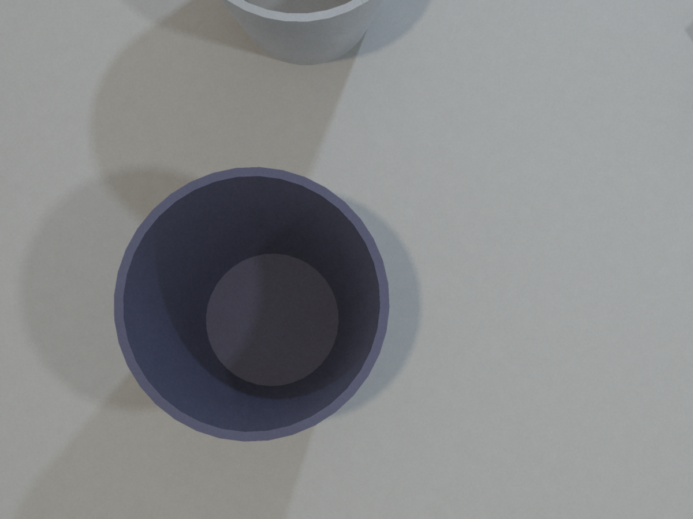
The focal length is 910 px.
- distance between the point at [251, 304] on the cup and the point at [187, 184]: 98 millimeters
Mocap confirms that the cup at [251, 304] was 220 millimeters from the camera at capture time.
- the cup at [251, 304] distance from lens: 220 millimeters
